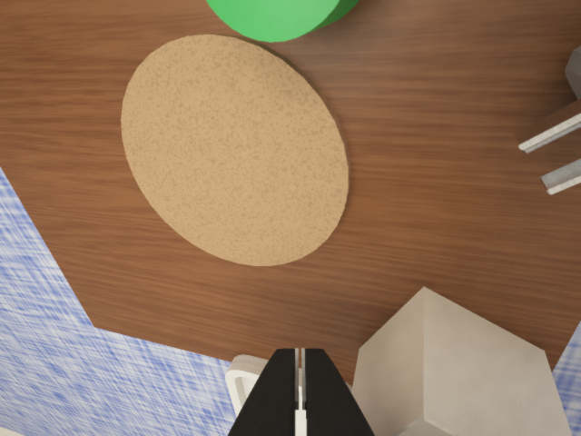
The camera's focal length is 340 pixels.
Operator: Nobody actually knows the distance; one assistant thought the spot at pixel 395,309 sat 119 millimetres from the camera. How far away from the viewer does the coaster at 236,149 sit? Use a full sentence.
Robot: Measured from the camera, the coaster at 236,149 is 122 millimetres away.
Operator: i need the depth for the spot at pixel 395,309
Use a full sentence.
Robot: The spot at pixel 395,309 sits 145 millimetres from the camera.
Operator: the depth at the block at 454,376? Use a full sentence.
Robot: The block at 454,376 sits 107 millimetres from the camera.
